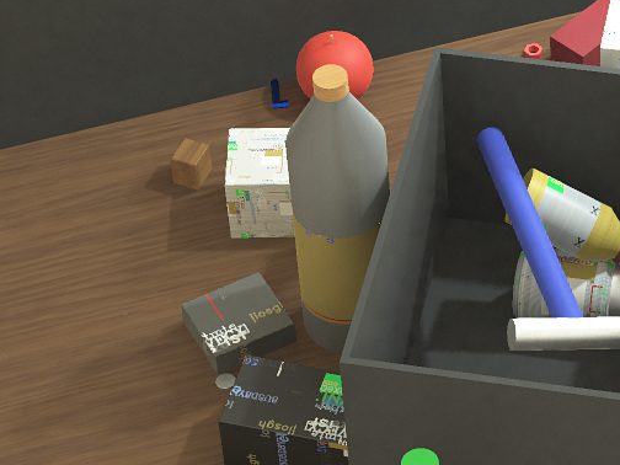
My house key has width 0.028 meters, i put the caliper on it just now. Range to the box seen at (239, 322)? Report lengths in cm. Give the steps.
Actual size ≈ 8.5 cm
Edge pixels: (195, 341), (280, 304)
Apparent size = √((280 − 195)² + (341 − 304)²) = 93 px
Focal length ≈ 3200 px
Distance from the camera = focal length × actual size / apparent size = 3200 × 8.5 / 93 = 292.5 cm
